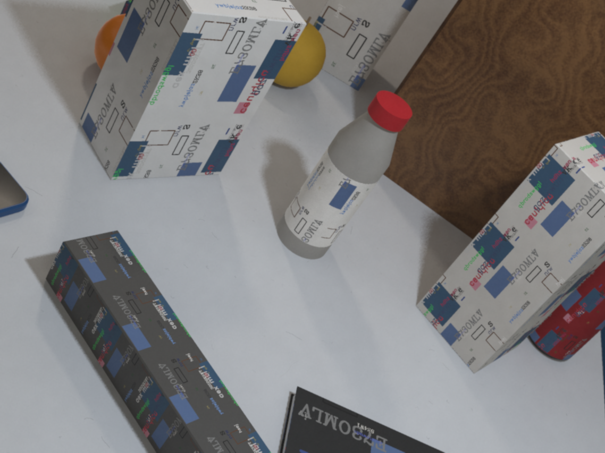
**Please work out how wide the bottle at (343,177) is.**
The physical width of the bottle at (343,177) comes out to 4.4cm.

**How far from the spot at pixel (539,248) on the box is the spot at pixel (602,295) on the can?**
A string stretched from the spot at pixel (602,295) on the can to the spot at pixel (539,248) on the box would measure 11cm.

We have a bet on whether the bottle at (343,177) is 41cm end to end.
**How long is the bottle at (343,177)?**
The overall length of the bottle at (343,177) works out to 15.2cm.

